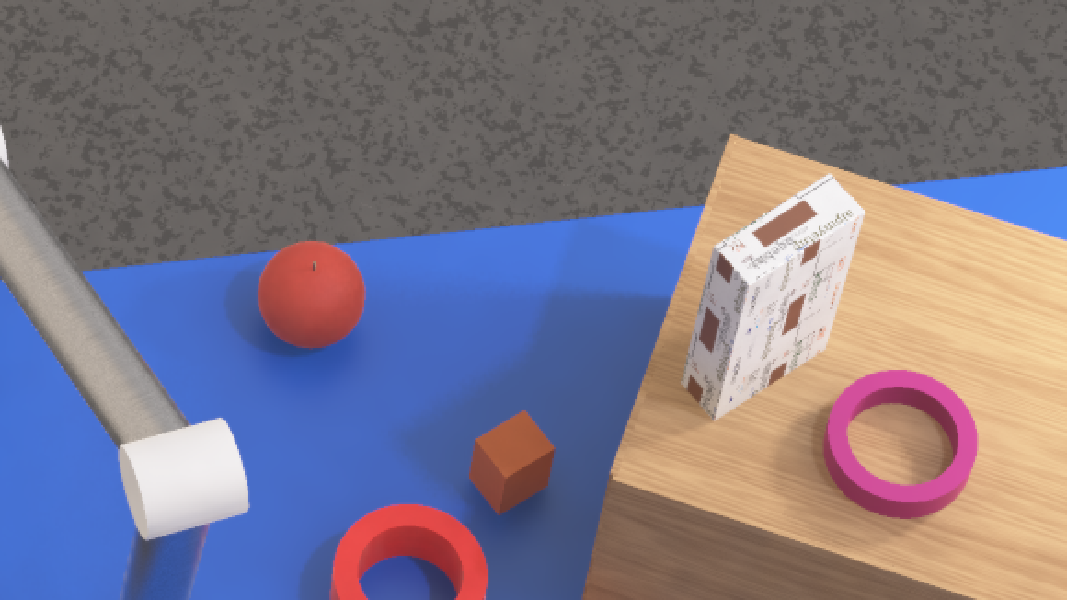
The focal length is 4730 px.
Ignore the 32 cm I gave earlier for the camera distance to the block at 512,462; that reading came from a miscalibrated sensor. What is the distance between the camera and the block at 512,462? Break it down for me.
Real size ≈ 6.4 cm
Edges: (477, 485), (547, 438)
Size in the image = √((547 - 477)² + (485 - 438)²) = 84 px
Distance from the camera = focal length · real size / size in the image = 4730 · 6.4 / 84 = 360.4 cm
